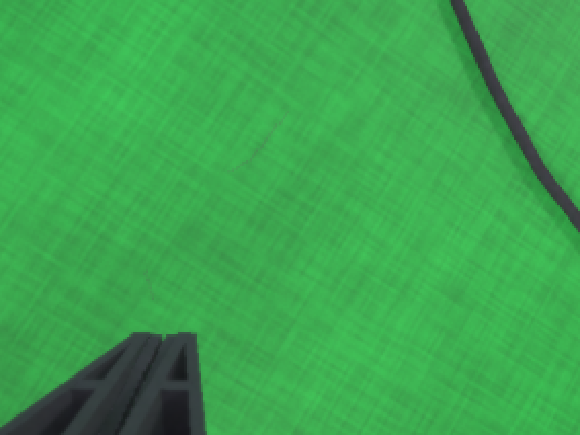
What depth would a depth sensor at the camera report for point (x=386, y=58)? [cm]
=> Roughly 17.4cm.
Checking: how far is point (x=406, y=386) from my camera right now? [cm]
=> Around 18.4cm.
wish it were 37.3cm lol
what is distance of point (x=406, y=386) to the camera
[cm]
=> I'd estimate 18.4cm.
